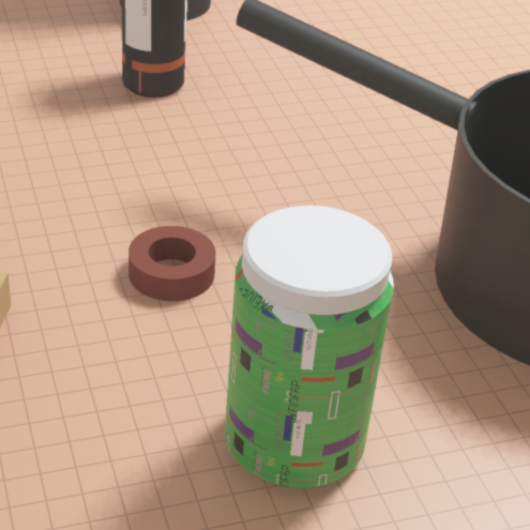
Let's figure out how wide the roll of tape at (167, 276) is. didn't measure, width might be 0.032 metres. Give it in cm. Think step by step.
Depth ≈ 75.8 cm
Endpoints: (129, 263), (214, 263)
Span in pixels = 214 − 129 = 85 px
Focal length ≈ 1150 px
Physical span = depth × span in pixels / focal length = 75.8 × 85 / 1150 = 5.6 cm
